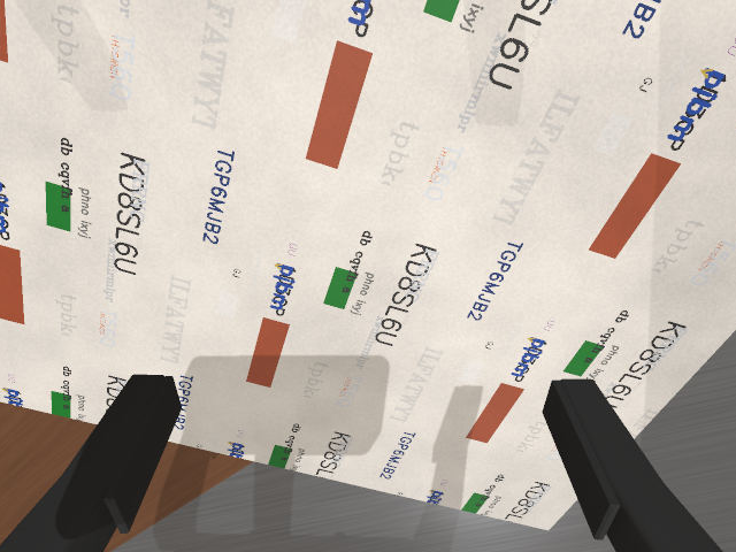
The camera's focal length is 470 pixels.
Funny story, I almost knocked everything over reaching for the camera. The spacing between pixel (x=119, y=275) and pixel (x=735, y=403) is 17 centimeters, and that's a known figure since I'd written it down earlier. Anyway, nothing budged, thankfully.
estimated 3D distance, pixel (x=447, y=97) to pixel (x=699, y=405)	11 centimeters
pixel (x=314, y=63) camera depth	9 centimeters
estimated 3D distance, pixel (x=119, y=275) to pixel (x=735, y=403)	17 centimeters
